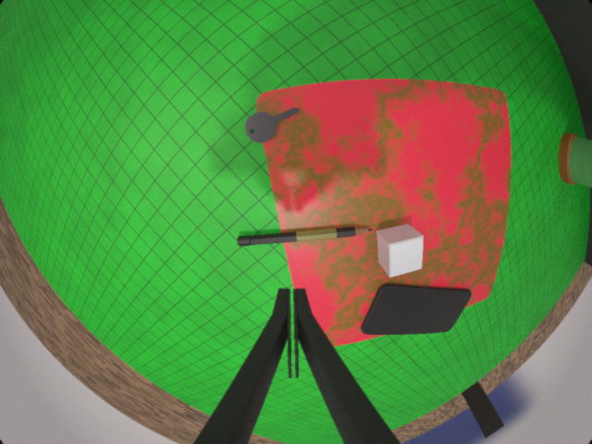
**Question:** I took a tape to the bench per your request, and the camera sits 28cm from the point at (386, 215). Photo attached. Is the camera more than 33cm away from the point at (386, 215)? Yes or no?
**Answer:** no

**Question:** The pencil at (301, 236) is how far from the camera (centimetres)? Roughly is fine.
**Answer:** approximately 27cm

